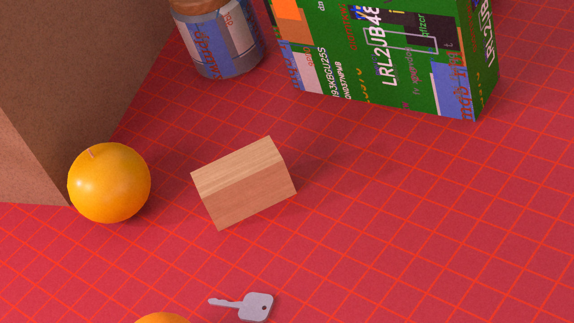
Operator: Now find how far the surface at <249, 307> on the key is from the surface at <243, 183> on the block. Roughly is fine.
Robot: roughly 0.11m
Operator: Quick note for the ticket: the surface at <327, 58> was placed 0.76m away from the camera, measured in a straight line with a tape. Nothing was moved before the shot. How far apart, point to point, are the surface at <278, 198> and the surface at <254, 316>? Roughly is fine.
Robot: roughly 0.12m
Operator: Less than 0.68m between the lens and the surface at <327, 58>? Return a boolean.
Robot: false
